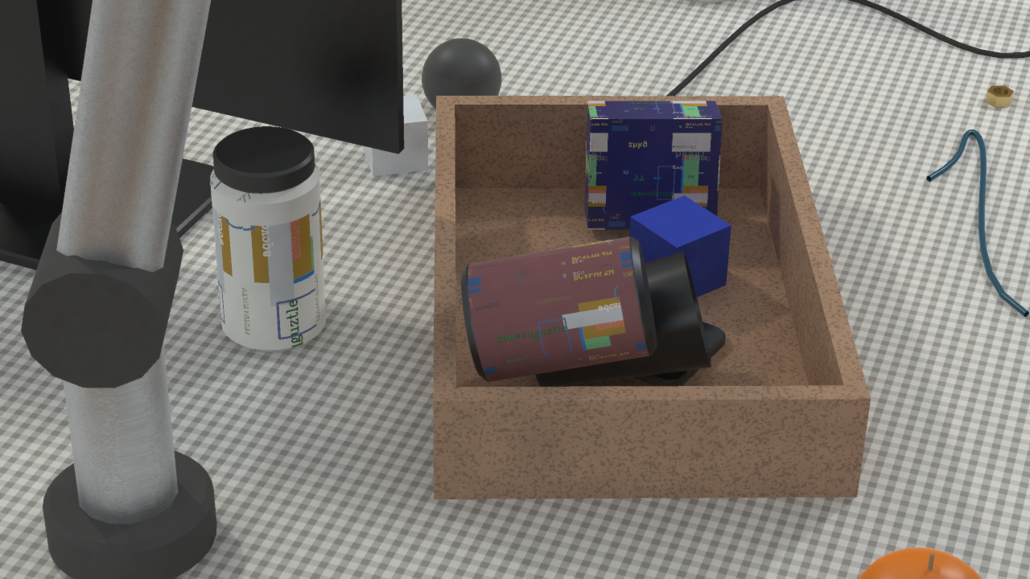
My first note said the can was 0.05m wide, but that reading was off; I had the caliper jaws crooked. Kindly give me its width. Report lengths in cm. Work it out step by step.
Distance from the camera: about 124.4 cm
Edge pixels: (548, 251), (567, 368)
Span in pixels = sqrt((567 - 548)^2 + (368 - 251)^2) = 119 px
Focal length: about 2050 px
Real span = distance from the camera * span in pixels / focal length = 124.4 * 119 / 2050 = 7.2 cm
